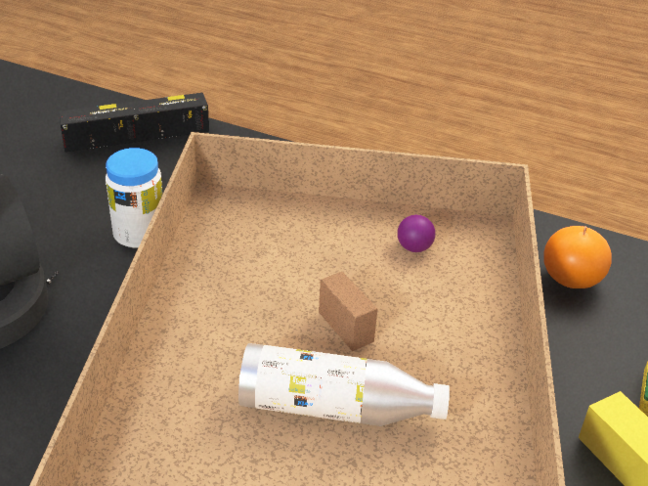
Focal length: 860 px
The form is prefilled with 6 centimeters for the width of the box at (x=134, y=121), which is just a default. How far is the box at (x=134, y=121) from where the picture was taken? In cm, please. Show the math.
True size: about 5.3 cm
Edges: (132, 102), (137, 141)
Size in the image = sqrt((137 - 132)^2 + (141 - 102)^2) = 39 px
Distance from the camera = focal length * true size / size in the image = 860 * 5.3 / 39 = 116.9 cm
